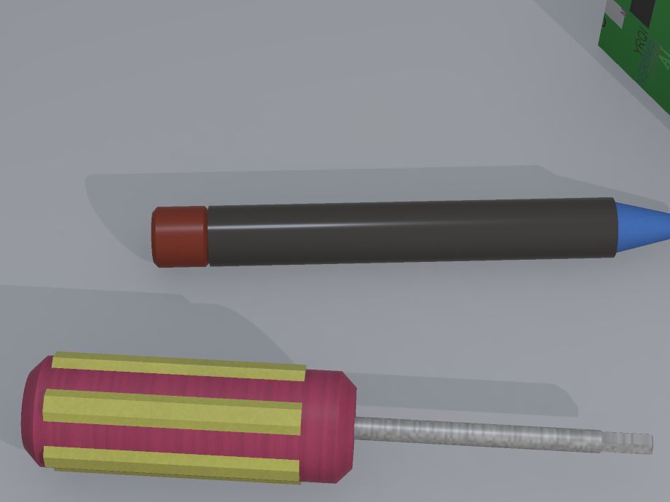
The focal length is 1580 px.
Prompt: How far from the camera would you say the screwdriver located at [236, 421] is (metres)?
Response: 0.298

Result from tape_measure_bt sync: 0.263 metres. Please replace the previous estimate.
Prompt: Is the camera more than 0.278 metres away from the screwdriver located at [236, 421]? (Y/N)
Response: N

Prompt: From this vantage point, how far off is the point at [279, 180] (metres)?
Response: 0.317

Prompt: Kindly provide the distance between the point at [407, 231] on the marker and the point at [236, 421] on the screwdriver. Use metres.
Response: 0.055

